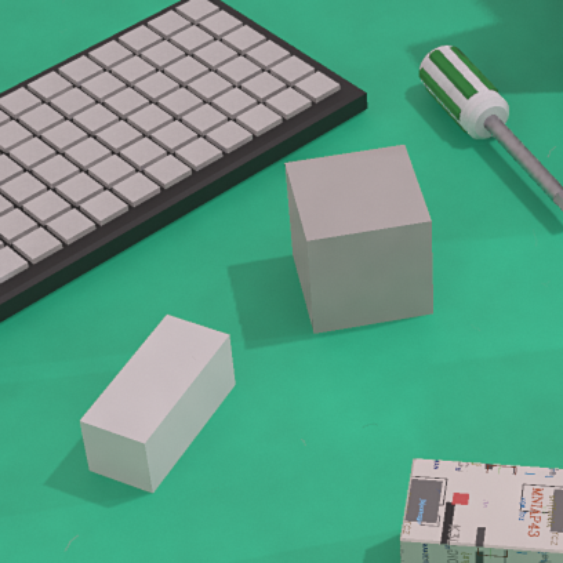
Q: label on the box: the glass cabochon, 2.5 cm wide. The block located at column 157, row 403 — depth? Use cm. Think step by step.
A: Real size ~ 4.2 cm
Edges: (120, 372), (198, 432)
Size in the image = sqrt((198 - 120)**2 + (432 - 372)**2) = 98 px
Focal length ~ 2010 px
Distance = focal length * real size / size in the image = 2010 * 4.2 / 98 = 86.1 cm
